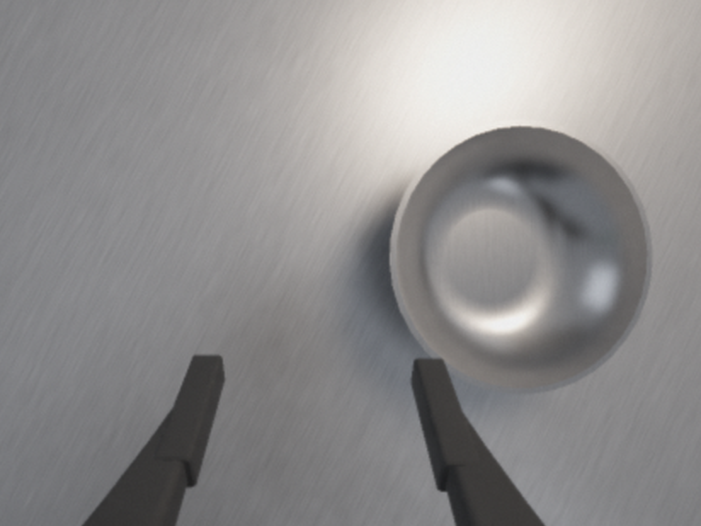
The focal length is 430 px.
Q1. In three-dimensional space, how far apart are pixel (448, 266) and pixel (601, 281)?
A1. about 3 inches

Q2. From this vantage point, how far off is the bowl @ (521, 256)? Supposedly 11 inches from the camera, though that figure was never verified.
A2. about 10 inches

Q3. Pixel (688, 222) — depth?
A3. about 11 inches

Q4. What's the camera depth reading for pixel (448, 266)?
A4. about 10 inches

